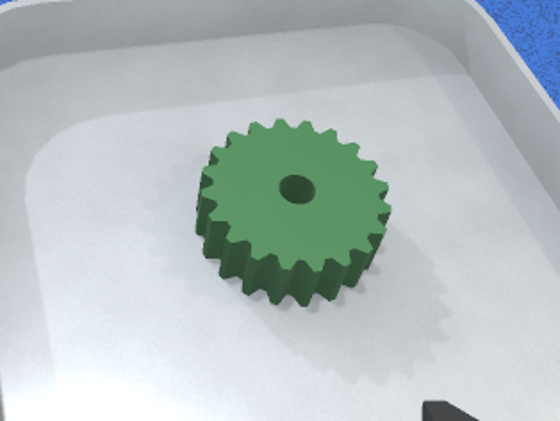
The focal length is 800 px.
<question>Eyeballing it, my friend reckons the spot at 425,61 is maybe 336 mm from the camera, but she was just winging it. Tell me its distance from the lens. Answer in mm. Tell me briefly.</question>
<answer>It's roughly 303 mm from the lens.</answer>
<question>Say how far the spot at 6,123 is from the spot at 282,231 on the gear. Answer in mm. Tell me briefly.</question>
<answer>I'd say 98 mm.</answer>
